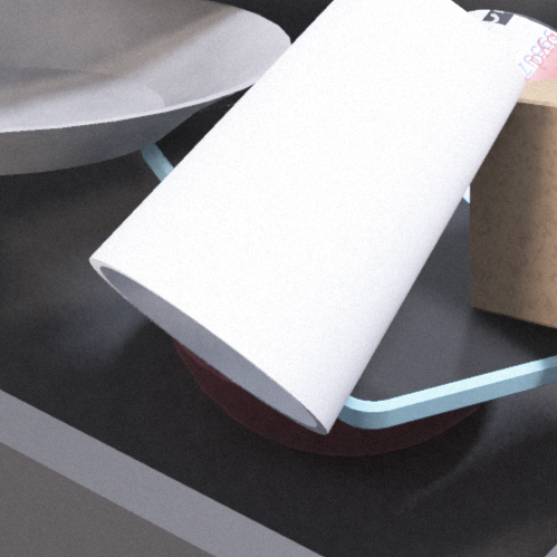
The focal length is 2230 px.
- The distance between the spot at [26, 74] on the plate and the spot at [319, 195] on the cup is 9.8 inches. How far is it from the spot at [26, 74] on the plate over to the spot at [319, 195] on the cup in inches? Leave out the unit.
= 9.8
